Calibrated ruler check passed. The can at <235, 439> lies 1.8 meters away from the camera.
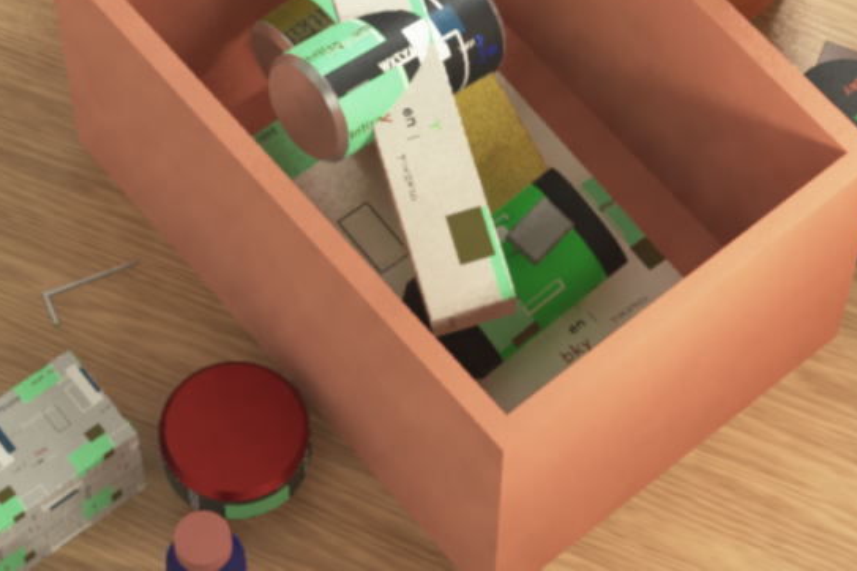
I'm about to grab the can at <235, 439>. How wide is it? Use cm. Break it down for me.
Depth ≈ 180.0 cm (your figure)
Endpoints: (160, 440), (310, 440)
Size in the image = 310 - 160 = 150 px
Focal length ≈ 3400 px
Real size = depth × size in the image / focal length = 180.0 × 150 / 3400 = 7.9 cm
